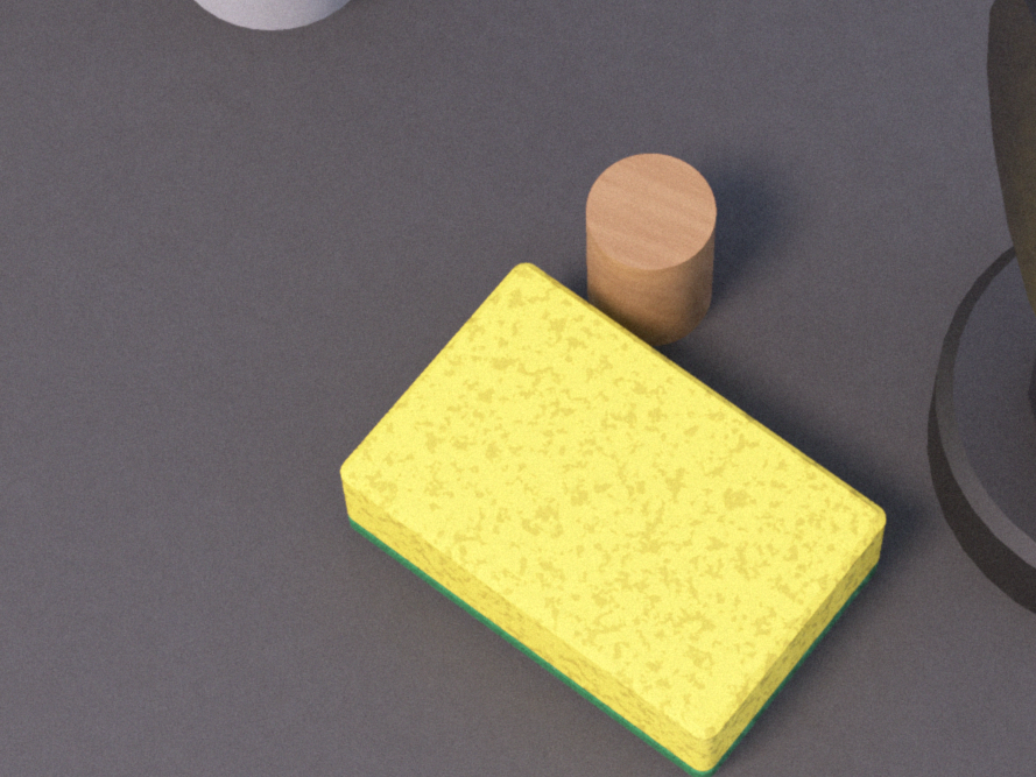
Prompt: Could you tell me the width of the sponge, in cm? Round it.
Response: 8cm

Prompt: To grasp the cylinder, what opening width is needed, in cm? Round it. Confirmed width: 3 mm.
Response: I think there's been a mix-up: it looks like 3cm, not 3 mm.

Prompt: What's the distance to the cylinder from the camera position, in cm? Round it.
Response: 92cm

